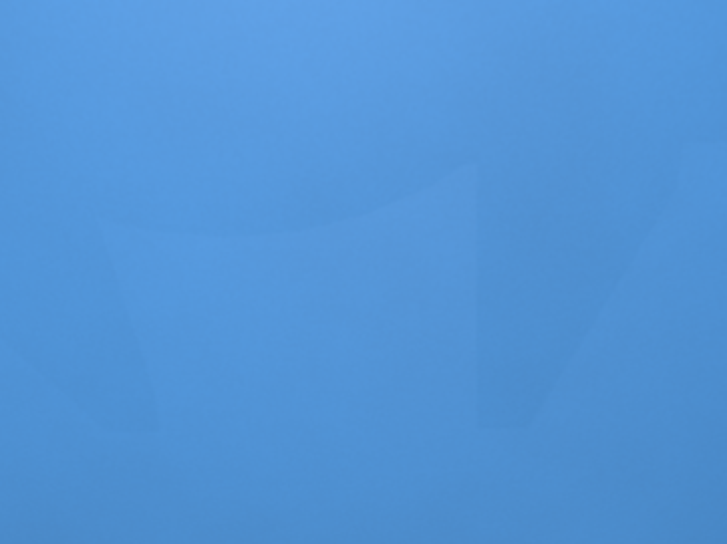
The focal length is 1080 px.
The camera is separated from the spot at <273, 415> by 16.2 centimetres.
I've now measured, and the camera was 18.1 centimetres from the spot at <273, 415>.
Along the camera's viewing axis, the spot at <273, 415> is 18.1 centimetres out.
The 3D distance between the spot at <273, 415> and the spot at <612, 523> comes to 6.4 centimetres.
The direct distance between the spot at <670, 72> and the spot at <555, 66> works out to 1.6 centimetres.
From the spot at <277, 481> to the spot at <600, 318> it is 6.2 centimetres.
